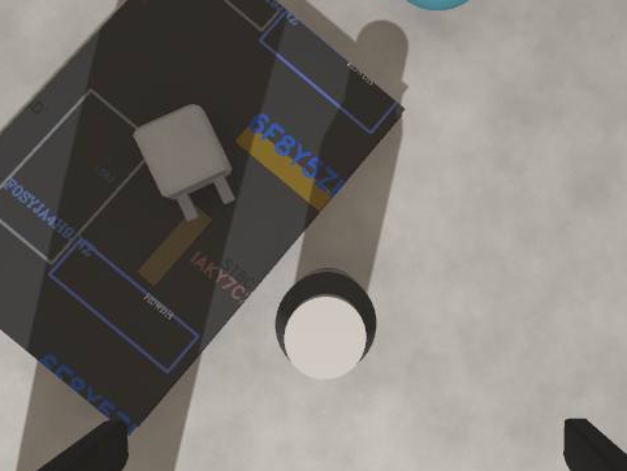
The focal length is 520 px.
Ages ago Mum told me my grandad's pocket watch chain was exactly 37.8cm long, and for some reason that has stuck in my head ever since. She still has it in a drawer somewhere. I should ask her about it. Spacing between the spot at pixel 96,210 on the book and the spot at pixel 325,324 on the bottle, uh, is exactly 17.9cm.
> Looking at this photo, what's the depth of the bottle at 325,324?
That's 19.4cm.
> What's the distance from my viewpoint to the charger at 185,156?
Depth: 28.9cm.
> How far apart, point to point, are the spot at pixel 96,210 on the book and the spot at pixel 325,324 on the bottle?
That's given as 17.9cm.
